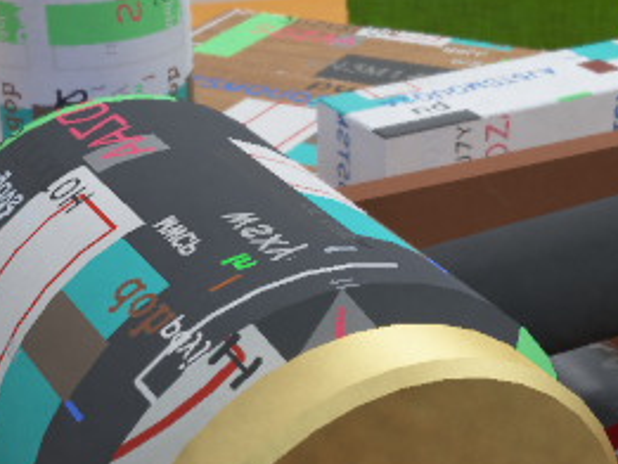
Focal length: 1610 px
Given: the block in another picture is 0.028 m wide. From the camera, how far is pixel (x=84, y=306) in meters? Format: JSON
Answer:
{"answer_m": 0.238}
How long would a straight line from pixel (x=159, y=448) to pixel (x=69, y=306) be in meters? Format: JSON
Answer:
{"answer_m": 0.036}
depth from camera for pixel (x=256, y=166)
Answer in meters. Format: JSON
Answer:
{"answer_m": 0.267}
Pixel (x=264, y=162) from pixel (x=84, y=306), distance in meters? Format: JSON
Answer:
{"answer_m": 0.047}
